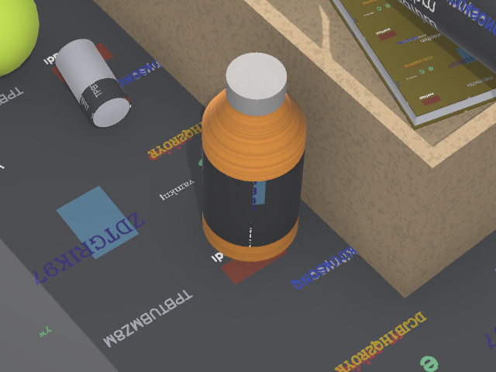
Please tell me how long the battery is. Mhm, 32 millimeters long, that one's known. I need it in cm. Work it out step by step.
Actual size = 3.2 cm (your figure)
No estimate is needed, so the answer is 3.2 cm.
